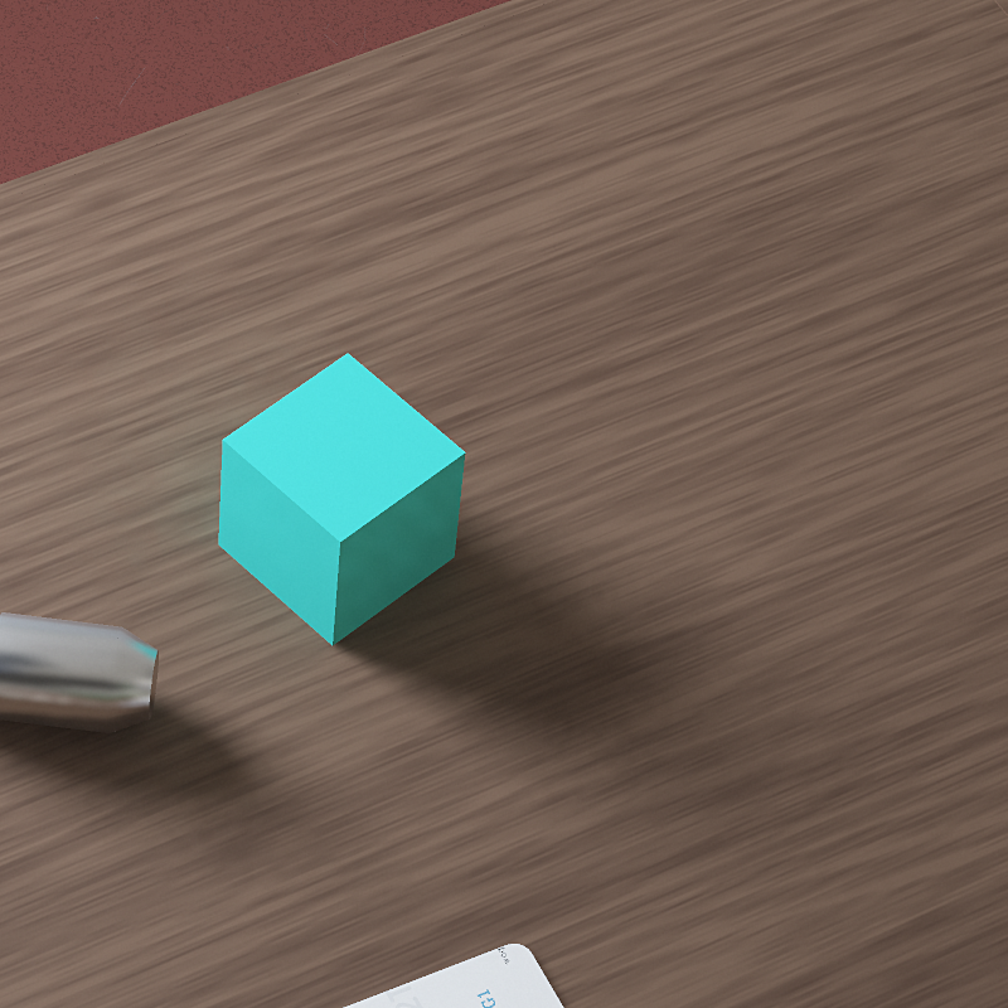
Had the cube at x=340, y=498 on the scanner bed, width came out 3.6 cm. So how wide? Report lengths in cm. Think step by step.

Actual size = 3.6 cm (your figure)
No estimate is needed, so the answer is 3.6 cm.
